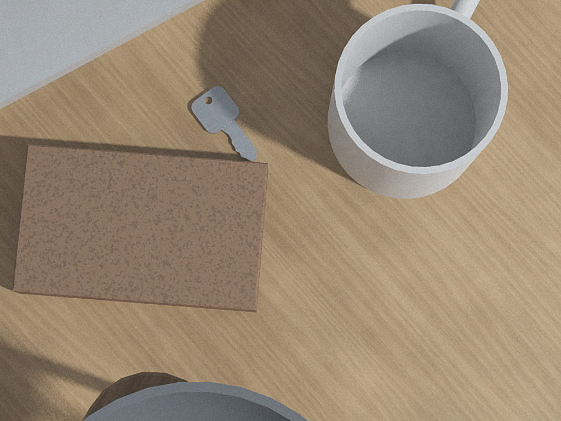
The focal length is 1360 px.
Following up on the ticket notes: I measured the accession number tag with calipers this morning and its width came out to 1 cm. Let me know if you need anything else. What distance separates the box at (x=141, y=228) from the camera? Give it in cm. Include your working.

True size ≈ 7.2 cm
Endpoints: (134, 302), (146, 153)
Apparent size = √((146 − 134)² + (302 − 153)²) = 149 px
Distance = focal length × true size ÷ apparent size = 1360 × 7.2 ÷ 149 = 65.7 cm
